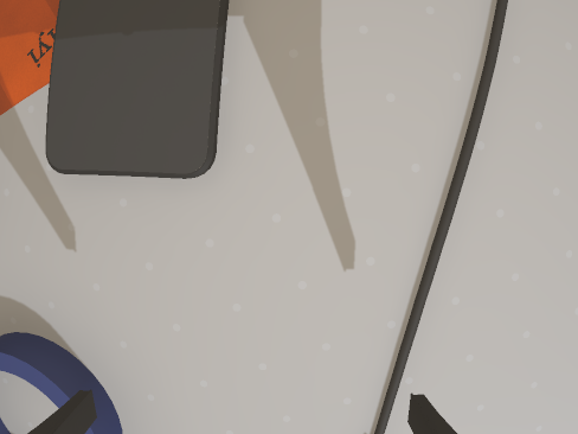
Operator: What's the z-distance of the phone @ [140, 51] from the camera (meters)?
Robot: 0.153 meters
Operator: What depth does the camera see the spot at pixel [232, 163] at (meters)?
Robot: 0.165 meters
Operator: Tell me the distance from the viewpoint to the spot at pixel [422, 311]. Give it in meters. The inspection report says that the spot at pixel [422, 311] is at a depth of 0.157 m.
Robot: 0.157 meters
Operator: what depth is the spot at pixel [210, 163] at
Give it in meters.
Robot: 0.152 meters
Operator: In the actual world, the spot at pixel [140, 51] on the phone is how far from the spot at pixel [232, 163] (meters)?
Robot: 0.055 meters
